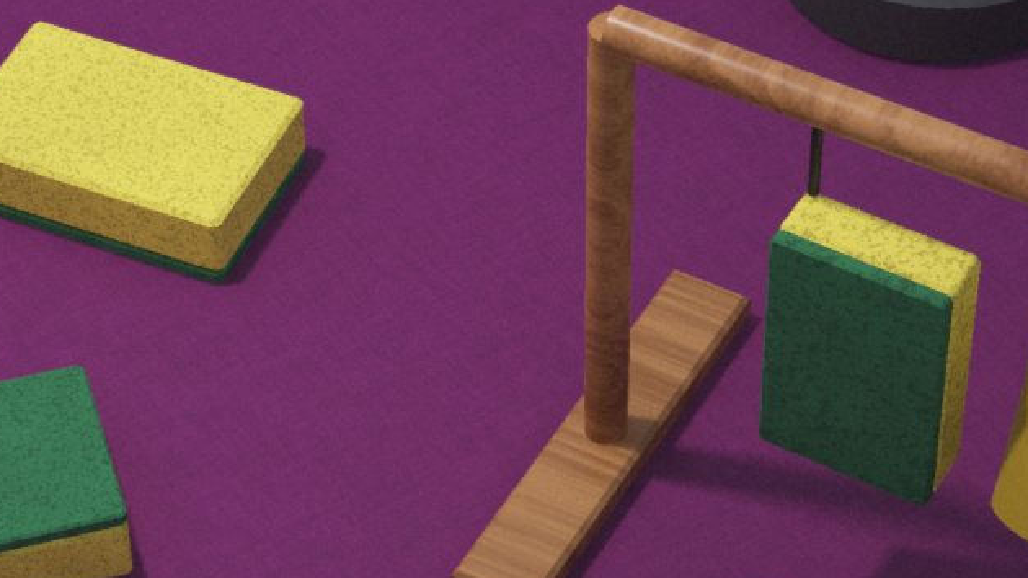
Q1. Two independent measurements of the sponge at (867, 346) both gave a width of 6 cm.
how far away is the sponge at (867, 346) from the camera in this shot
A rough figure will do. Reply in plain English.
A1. That's 112 cm.

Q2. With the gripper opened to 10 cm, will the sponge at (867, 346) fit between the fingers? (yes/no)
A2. yes

